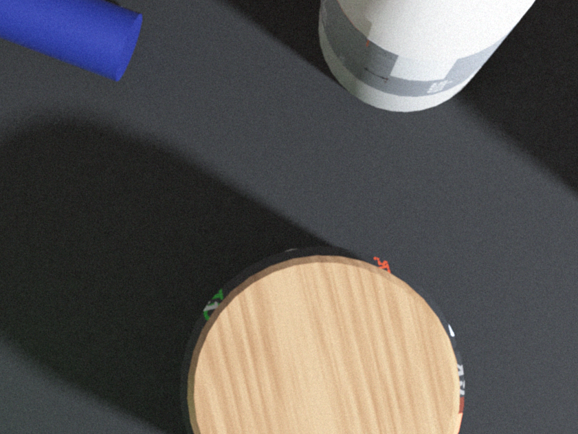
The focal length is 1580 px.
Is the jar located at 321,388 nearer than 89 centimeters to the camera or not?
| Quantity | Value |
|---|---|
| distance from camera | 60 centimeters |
yep
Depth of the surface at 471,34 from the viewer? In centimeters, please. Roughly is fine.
56 centimeters
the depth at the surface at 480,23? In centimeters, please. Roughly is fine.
56 centimeters
